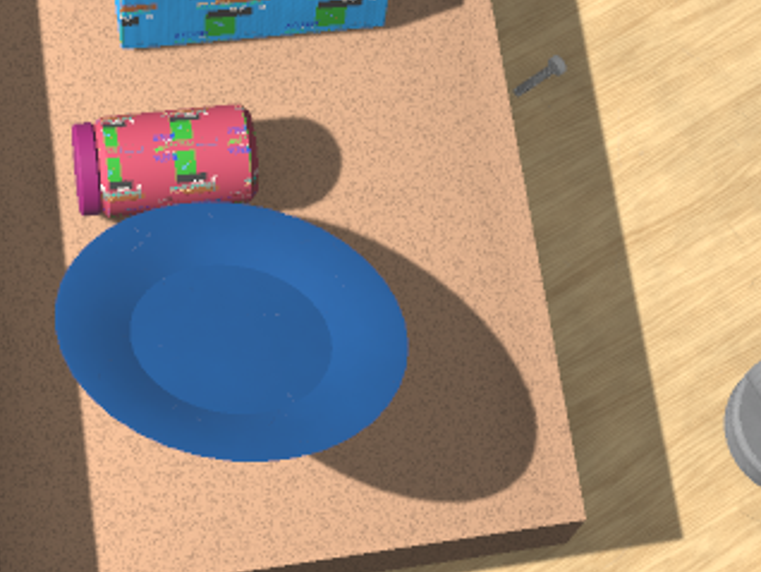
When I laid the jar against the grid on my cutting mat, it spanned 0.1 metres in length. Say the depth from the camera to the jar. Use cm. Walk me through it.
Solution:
Real span ≈ 10.0 cm, as given
Edge pixels: (74, 170), (257, 152)
Span in the image = √((257 - 74)² + (170 - 152)²) = 184 px
Focal length ≈ 2420 px
Depth = focal length · real span / span in the image = 2420 · 10.0 / 184 = 131.5 cm
